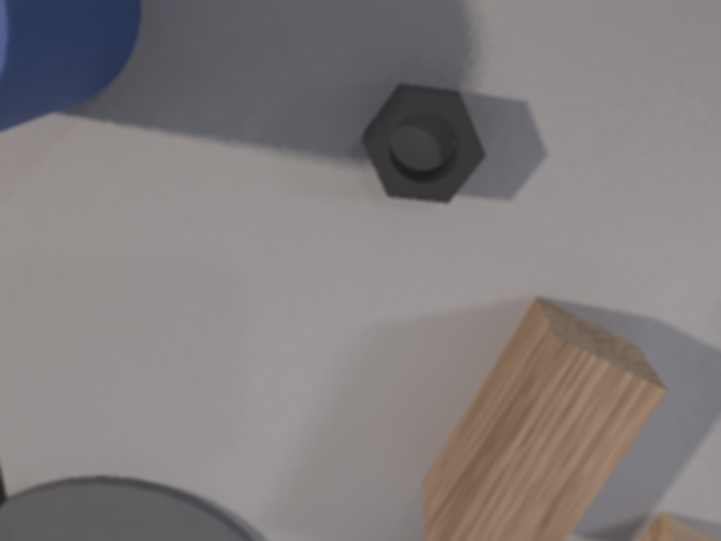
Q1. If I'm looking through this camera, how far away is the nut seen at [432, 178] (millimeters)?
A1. Estimated at 187mm.

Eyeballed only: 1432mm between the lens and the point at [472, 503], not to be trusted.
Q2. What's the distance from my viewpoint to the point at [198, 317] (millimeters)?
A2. Depth: 214mm.

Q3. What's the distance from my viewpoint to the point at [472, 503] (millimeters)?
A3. 201mm.

